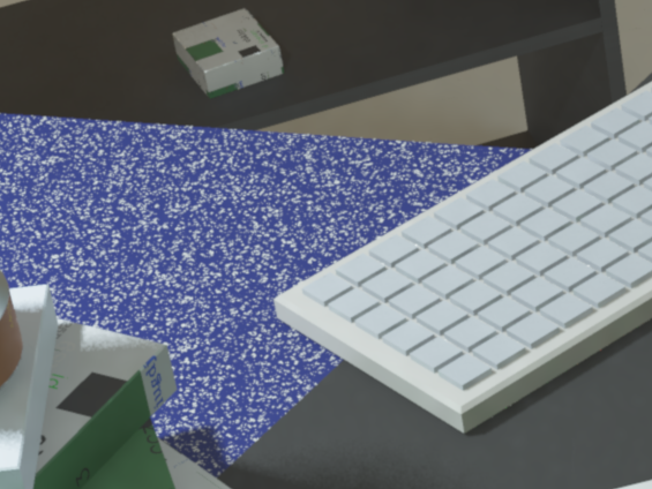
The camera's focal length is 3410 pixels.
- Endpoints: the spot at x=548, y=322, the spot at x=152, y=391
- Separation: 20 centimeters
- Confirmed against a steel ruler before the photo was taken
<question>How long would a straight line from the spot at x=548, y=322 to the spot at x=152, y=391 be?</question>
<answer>20 centimeters</answer>
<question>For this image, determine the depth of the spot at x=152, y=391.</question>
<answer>149 centimeters</answer>
